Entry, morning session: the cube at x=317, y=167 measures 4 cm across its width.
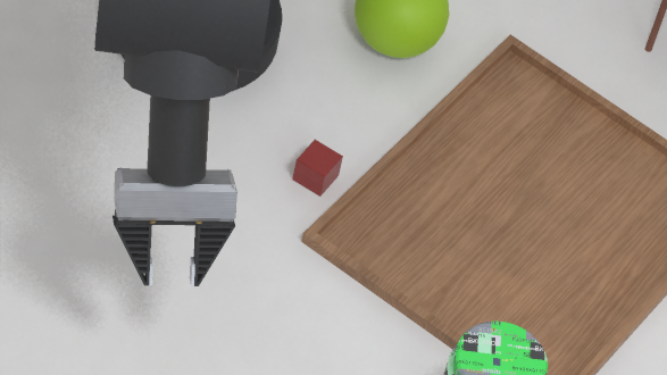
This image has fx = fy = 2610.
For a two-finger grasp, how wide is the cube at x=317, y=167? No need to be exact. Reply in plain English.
4 cm wide.

